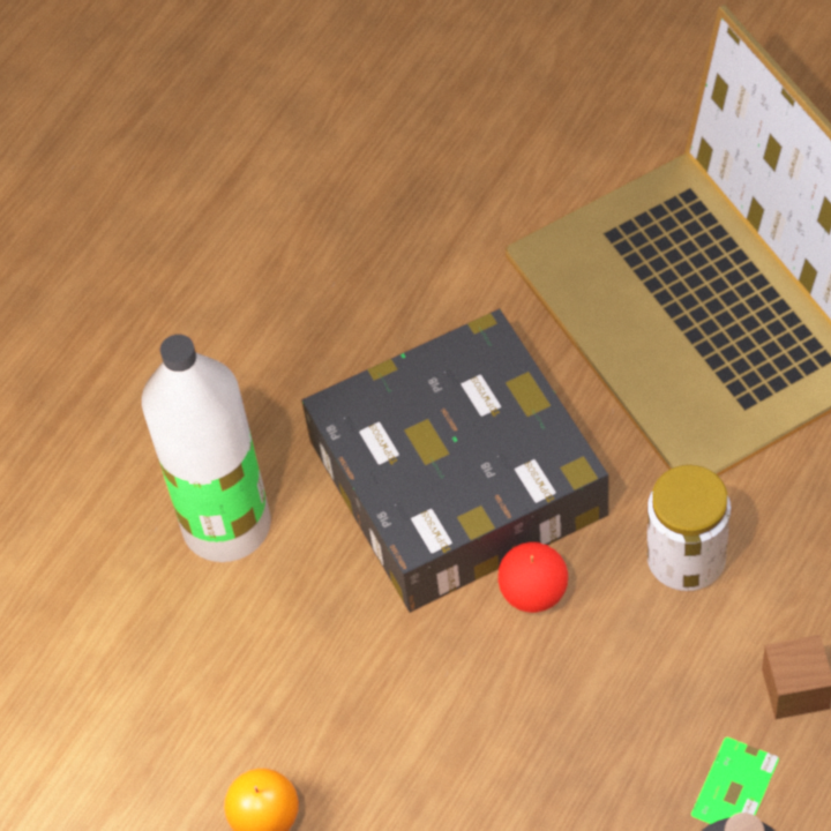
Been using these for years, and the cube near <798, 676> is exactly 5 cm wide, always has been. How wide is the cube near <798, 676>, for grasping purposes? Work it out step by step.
Physical size ≈ 5.0 cm (from the question)
Answer: 5.0 cm
